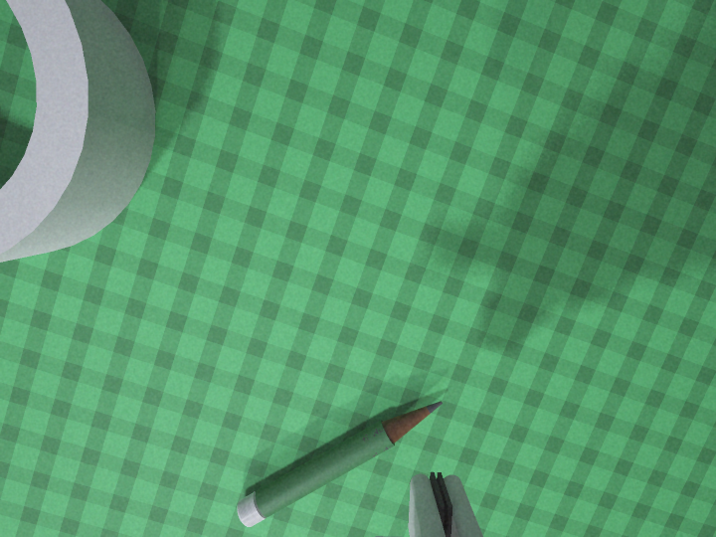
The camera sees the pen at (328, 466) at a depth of 7.4 inches.
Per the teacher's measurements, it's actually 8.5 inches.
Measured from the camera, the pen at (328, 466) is 8.5 inches away.
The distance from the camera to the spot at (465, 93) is 8.1 inches.
